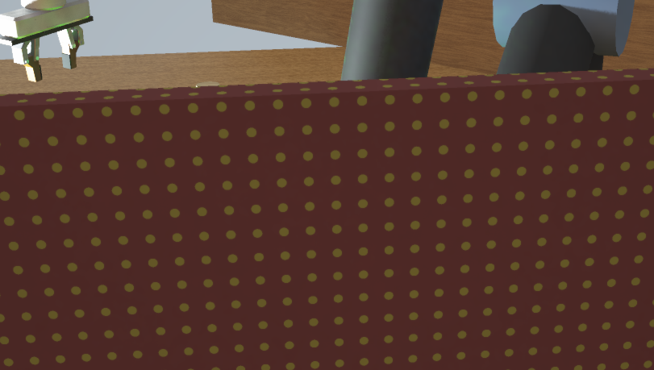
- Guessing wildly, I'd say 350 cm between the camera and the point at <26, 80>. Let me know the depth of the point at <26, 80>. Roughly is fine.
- approx. 481 cm
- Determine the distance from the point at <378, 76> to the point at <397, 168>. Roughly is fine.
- approx. 40 cm
